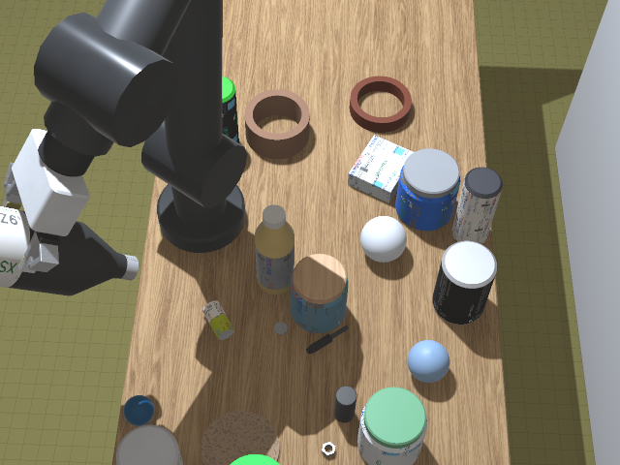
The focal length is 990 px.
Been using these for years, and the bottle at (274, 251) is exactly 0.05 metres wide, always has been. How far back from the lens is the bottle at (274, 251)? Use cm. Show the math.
Physical size ≈ 5.0 cm (as stated)
Opposite edges: (256, 249), (294, 249)
Size in the image = 294 − 256 = 38 px
Distance = focal length × physical size ÷ size in the image = 990 × 5.0 ÷ 38 = 130.3 cm
